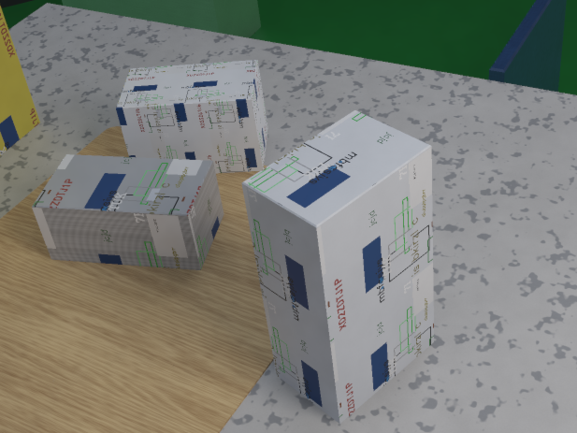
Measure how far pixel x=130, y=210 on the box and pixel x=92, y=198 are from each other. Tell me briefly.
~0.038 m

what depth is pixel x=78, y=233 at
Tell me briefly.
Around 0.713 m.

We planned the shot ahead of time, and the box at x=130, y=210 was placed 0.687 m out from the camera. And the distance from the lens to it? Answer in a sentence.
No need to estimate: it's 0.687 m.

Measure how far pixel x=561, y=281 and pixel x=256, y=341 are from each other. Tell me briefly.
0.226 m

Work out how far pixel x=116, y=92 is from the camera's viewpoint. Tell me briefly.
0.939 m.

